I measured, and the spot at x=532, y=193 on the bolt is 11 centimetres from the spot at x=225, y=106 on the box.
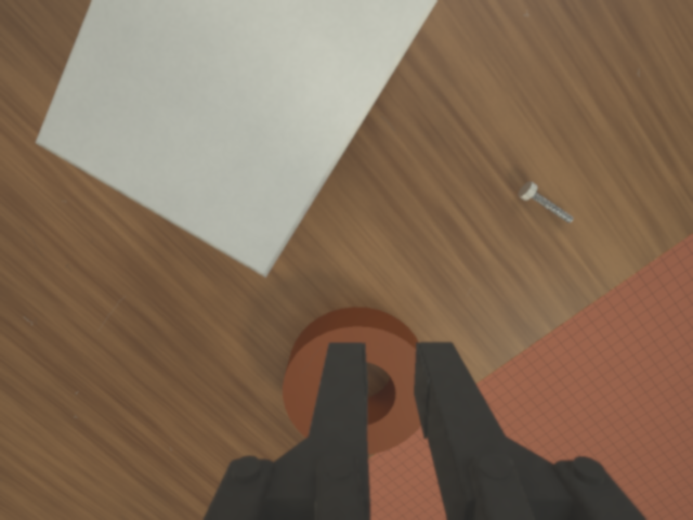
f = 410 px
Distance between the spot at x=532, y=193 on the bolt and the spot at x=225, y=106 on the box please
You said it's 11 centimetres.
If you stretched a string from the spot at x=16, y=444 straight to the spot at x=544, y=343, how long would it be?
Straight line: 113 centimetres.
